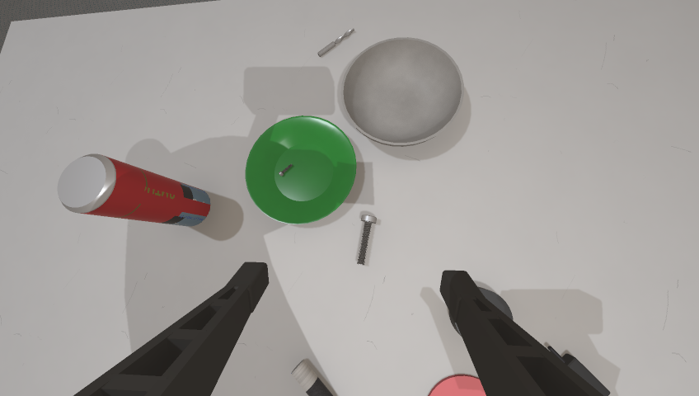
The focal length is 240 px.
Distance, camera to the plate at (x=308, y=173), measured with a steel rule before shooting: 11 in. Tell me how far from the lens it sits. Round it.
11 in
